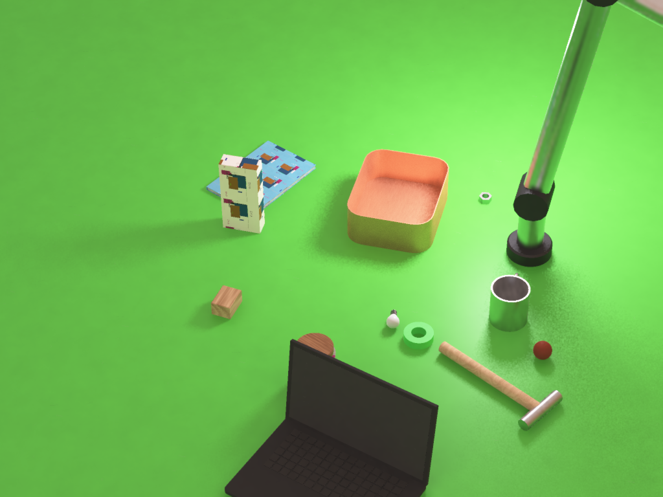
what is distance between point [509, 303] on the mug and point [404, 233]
0.33 metres

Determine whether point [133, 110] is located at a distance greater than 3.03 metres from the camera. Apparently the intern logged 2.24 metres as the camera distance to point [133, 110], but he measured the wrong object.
Yes

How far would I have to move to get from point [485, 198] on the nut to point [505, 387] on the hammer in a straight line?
0.61 metres

